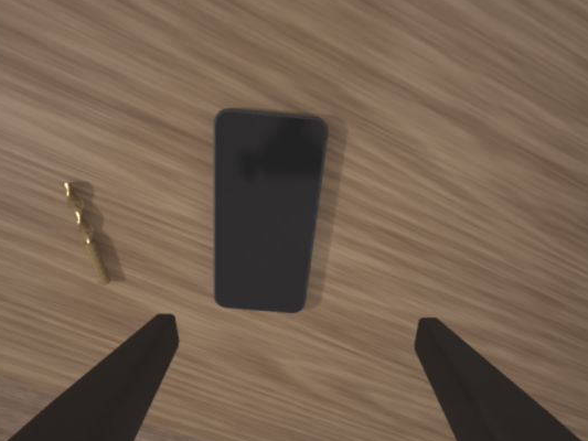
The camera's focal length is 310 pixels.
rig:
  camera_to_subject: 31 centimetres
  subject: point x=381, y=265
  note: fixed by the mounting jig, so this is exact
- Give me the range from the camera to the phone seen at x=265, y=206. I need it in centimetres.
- 27.4 centimetres
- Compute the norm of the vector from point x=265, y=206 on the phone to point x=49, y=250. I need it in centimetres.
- 22.4 centimetres
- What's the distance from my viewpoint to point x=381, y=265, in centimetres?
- 31 centimetres
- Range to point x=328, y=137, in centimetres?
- 26.4 centimetres
